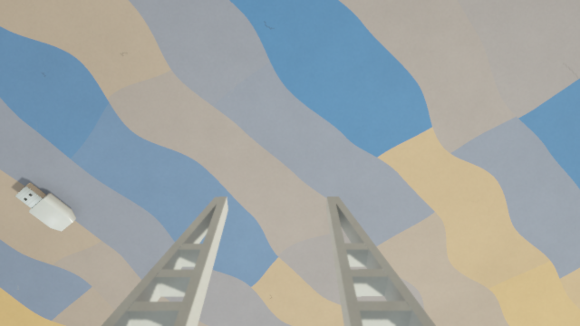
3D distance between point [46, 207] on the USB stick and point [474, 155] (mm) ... 268
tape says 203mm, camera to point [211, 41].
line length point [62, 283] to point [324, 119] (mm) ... 249
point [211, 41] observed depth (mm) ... 203
